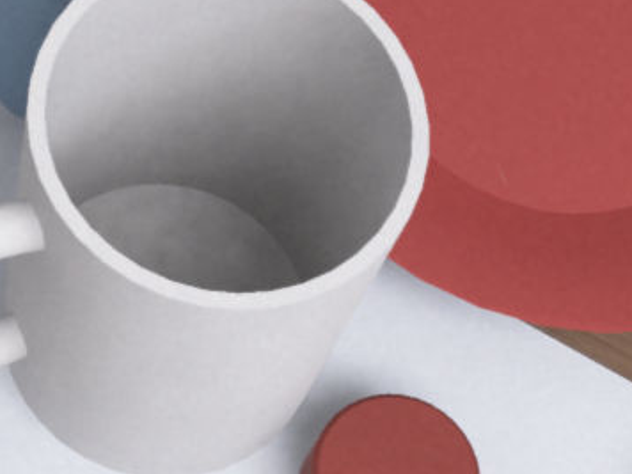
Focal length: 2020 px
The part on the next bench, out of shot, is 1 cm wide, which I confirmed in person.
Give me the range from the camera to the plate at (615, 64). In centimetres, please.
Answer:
49.8
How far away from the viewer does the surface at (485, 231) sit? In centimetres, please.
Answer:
46.6
